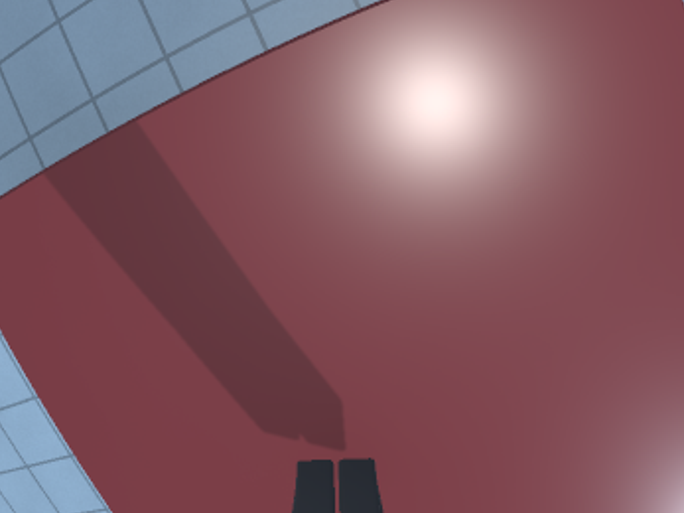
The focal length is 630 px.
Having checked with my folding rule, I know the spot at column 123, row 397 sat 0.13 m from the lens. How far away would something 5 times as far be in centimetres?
65
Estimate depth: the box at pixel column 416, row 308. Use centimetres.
11.3
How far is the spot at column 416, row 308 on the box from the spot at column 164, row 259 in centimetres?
4.8
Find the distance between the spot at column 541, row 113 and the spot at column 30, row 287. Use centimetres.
10.7
